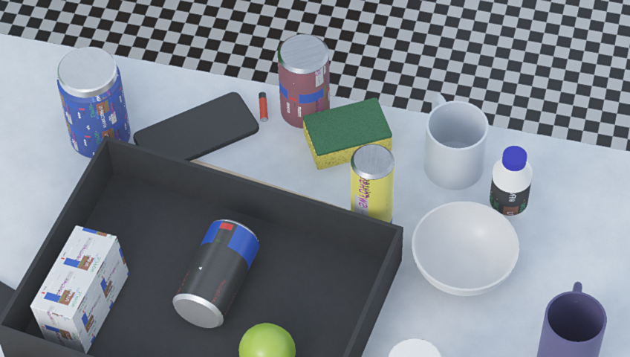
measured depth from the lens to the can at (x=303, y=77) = 6.7 feet
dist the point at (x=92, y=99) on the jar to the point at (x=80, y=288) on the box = 0.8 feet
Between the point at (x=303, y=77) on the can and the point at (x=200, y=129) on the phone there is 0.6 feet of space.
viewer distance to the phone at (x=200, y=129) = 7.5 feet
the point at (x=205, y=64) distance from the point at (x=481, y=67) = 1.8 feet
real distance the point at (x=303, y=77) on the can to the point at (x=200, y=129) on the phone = 0.6 feet
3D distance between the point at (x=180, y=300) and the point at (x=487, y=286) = 1.3 feet
